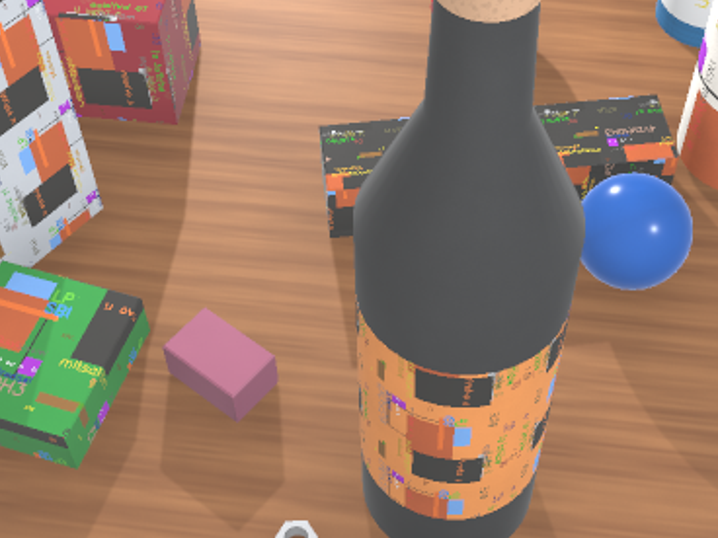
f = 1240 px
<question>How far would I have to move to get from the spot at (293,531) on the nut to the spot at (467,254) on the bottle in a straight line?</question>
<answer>The distance is about 21.1 cm.</answer>
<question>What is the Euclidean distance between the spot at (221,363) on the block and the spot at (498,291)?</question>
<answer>Estimated: 21.7 cm.</answer>
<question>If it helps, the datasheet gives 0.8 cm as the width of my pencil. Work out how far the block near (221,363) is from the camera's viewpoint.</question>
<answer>Roughly 56.7 cm from the viewpoint.</answer>
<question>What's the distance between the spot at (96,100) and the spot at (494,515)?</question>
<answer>roughly 32.7 cm</answer>
